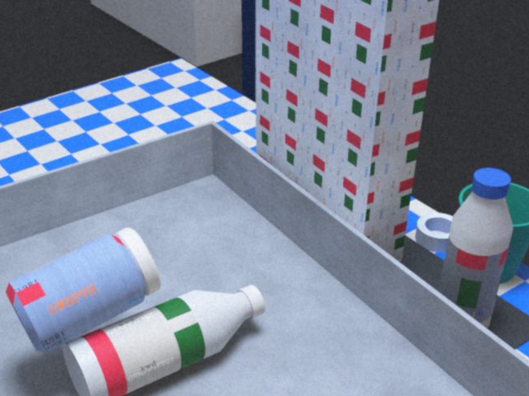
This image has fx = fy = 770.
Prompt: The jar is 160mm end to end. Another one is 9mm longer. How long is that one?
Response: 169mm

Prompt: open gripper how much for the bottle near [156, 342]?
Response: 80mm

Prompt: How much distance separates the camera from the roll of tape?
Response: 1113mm

